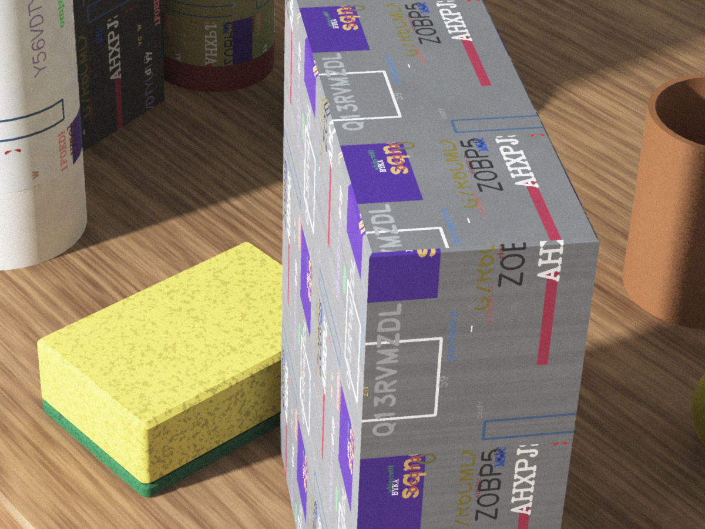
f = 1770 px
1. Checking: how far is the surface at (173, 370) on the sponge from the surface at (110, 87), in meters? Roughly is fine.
0.23 m
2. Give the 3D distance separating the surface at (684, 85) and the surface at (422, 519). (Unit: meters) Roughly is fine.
0.32 m
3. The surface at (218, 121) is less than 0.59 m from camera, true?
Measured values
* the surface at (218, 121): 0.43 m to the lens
yes
